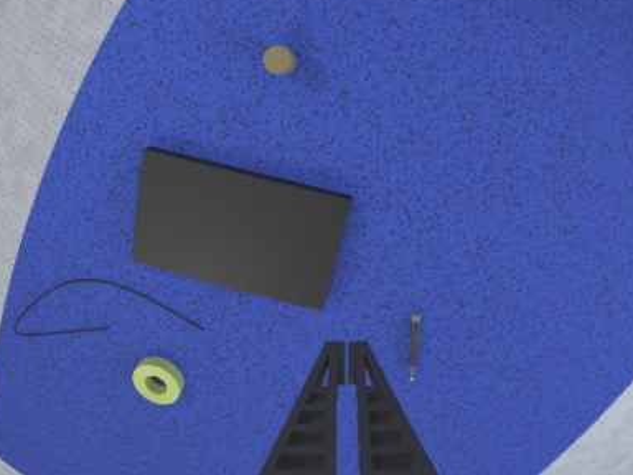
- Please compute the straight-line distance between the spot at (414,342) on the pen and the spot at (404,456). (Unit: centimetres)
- 42.7 centimeters.
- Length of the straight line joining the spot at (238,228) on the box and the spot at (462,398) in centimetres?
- 36.5 centimeters.
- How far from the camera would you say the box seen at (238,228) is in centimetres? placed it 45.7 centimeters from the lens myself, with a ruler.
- 45.7 centimeters.
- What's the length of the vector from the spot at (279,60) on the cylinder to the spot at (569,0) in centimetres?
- 31.8 centimeters.
